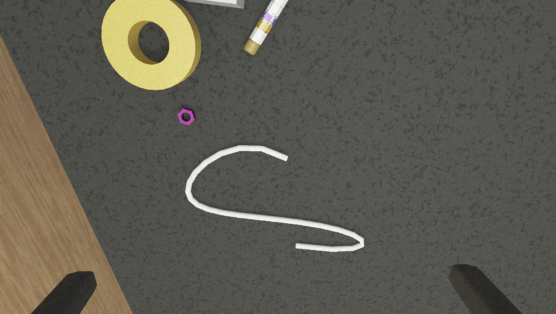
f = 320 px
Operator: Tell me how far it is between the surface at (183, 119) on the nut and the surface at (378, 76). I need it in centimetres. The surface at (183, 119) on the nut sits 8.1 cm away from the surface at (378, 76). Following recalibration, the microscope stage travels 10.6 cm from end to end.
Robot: 8.1
